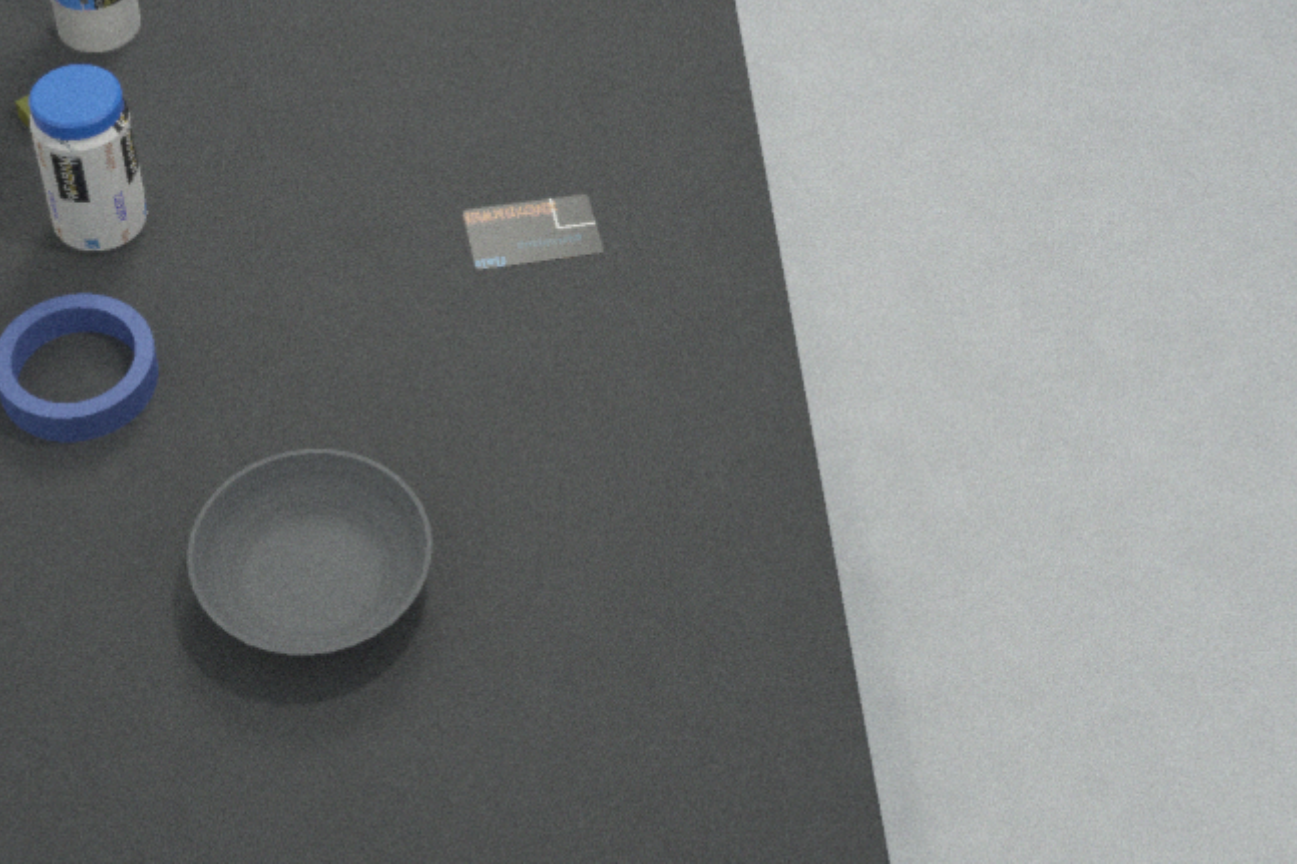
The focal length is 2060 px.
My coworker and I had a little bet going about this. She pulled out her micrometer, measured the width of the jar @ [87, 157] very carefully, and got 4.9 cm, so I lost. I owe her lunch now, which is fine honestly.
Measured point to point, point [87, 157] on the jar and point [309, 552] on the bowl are 23.9 cm apart.
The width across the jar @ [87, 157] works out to 4.9 cm.
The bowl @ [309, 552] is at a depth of 98.5 cm.
